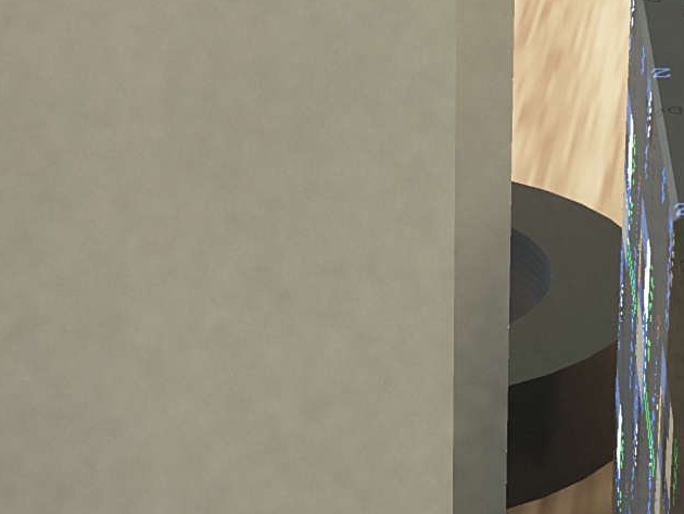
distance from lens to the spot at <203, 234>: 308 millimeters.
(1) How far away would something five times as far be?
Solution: 1540 millimeters
